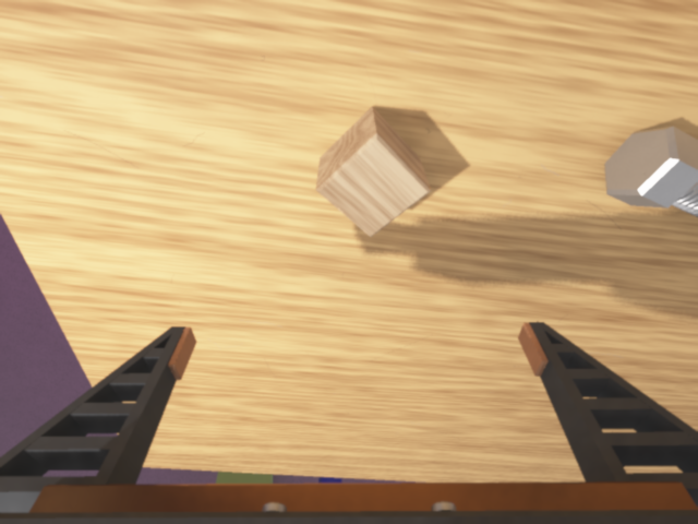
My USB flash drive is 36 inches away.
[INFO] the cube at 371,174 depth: 6 inches
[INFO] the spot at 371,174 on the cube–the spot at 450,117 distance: 2.1 inches
